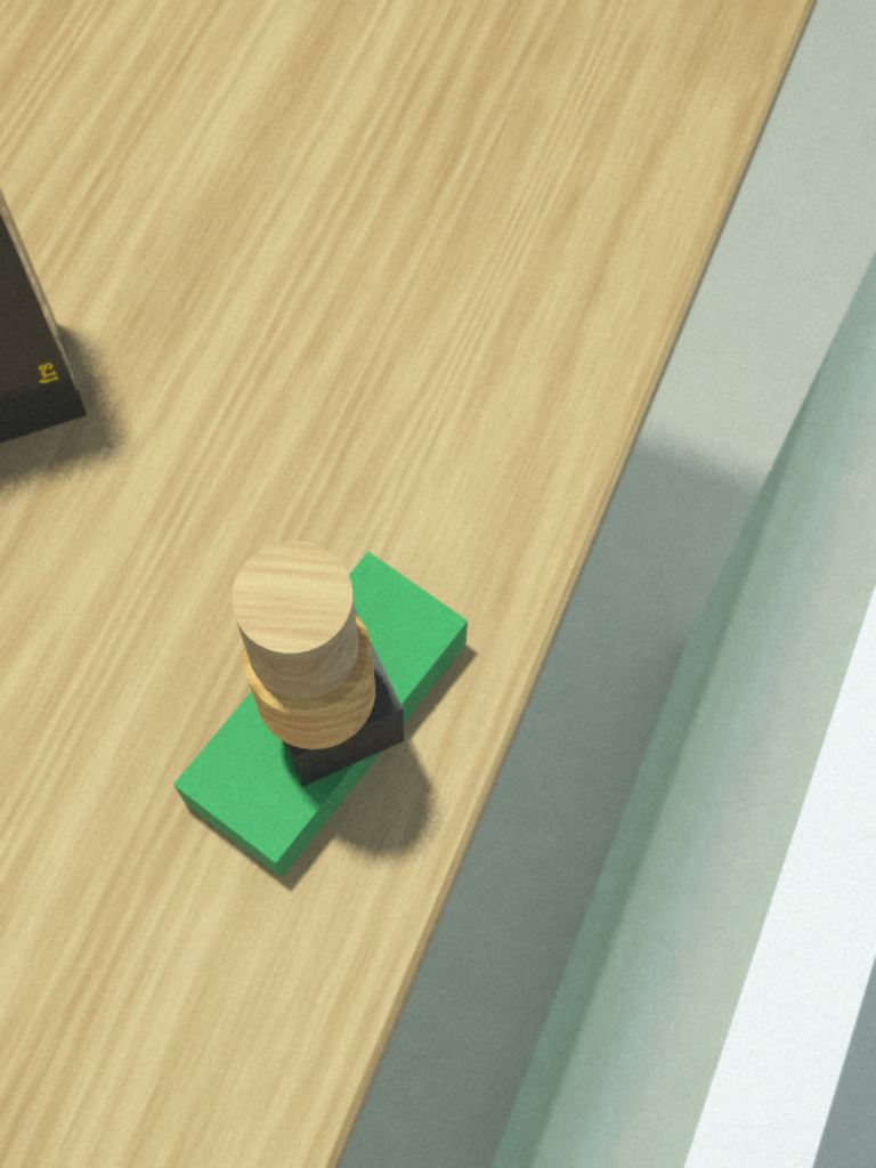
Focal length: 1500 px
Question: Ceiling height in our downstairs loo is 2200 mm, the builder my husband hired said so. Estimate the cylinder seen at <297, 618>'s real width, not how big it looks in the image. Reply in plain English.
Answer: Width-wise, the cylinder seen at <297, 618> comes in at 25 mm.

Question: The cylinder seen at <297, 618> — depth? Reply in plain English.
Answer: The range from the camera to the cylinder seen at <297, 618> is 327 mm.

